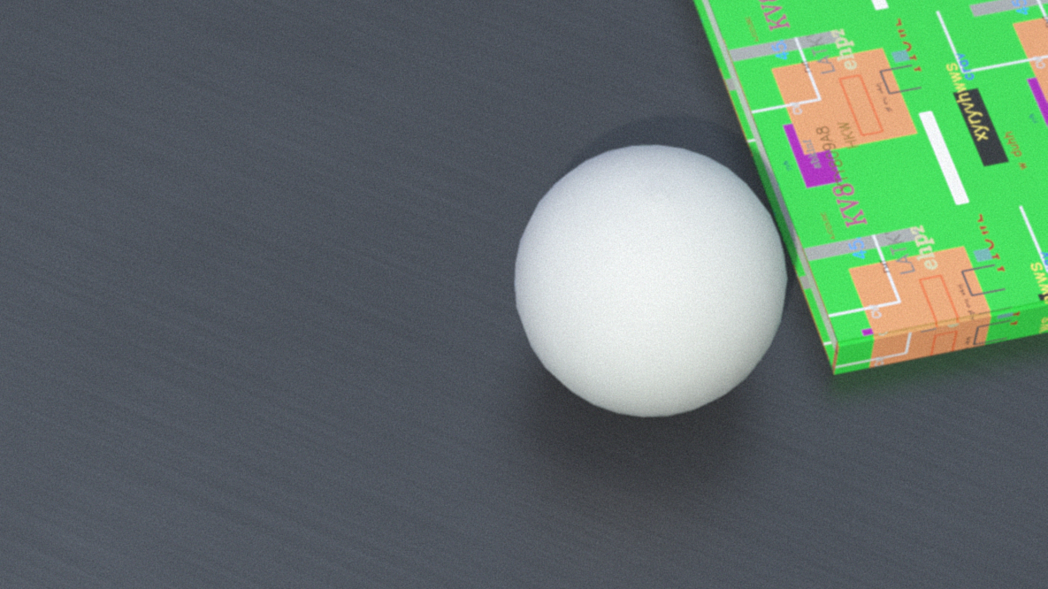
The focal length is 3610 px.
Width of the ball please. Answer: My estimate is 6.5 cm.
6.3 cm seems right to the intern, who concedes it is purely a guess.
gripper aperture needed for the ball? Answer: Close to 6.5 cm.
